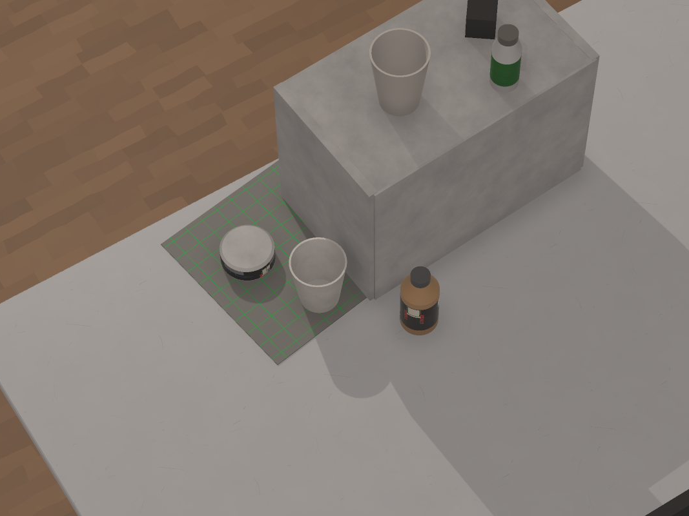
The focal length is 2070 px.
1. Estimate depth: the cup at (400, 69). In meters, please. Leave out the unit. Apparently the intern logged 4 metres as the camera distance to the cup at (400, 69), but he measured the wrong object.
2.99
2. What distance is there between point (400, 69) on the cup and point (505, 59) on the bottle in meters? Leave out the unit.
0.16
